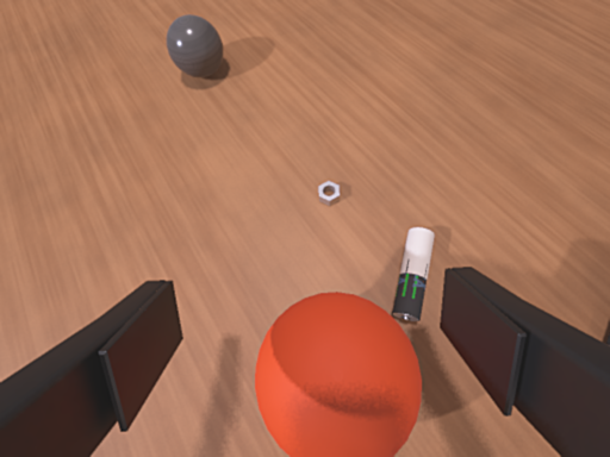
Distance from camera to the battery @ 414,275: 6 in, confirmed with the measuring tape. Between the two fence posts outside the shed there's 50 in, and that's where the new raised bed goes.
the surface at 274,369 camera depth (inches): 4
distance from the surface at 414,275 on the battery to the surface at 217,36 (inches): 8
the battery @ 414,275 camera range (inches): 6
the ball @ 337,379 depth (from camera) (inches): 4
